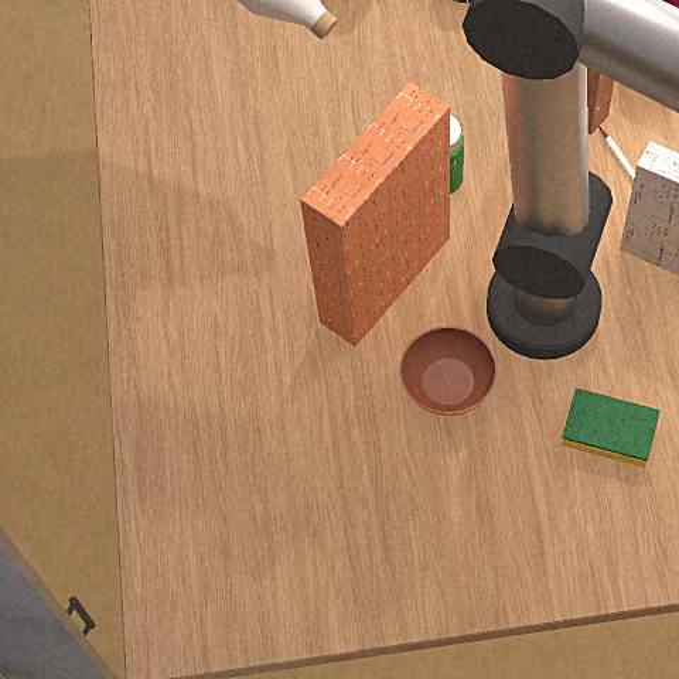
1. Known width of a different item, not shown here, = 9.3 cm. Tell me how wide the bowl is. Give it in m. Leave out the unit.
0.11
